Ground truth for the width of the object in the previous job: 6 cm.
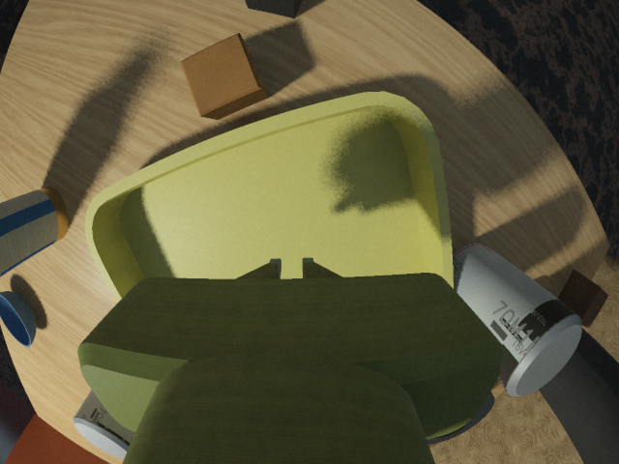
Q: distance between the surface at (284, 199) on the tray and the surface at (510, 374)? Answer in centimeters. around 18.5 centimetres
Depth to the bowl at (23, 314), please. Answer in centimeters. around 19.4 centimetres
